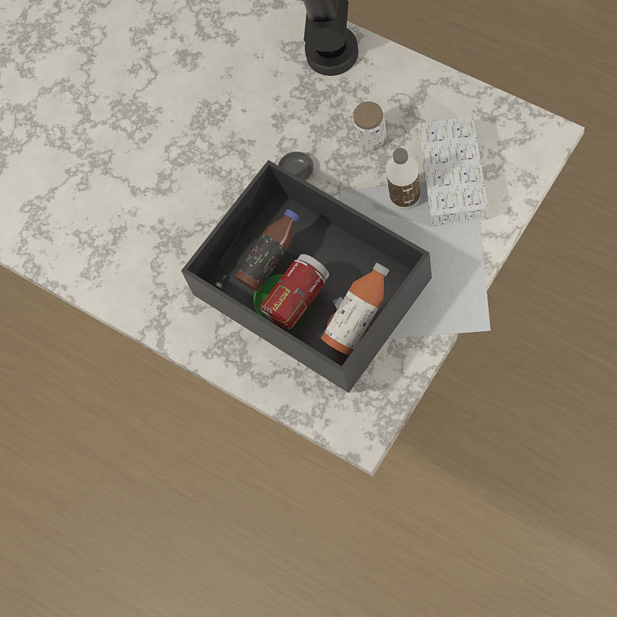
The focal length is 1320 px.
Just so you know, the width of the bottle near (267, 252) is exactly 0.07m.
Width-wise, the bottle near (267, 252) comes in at 0.07m.
